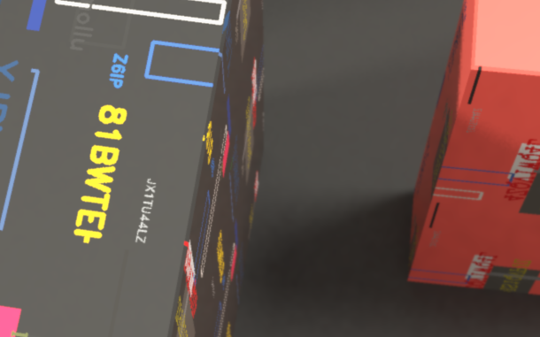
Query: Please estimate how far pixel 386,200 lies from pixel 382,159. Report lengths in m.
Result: Going straight from pixel 386,200 to pixel 382,159 covers 0.017 meters.
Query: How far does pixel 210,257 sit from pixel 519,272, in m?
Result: Taking depth into account, pixel 519,272 and pixel 210,257 are 0.164 meters apart.
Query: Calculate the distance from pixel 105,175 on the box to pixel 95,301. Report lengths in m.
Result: The distance from pixel 105,175 on the box to pixel 95,301 is 0.03 meters.
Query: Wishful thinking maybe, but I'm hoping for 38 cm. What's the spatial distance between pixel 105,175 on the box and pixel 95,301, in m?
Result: The 3D distance between pixel 105,175 on the box and pixel 95,301 comes to 0.03 meters.
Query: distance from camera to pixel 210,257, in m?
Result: The camera sees pixel 210,257 at a depth of 0.375 meters.
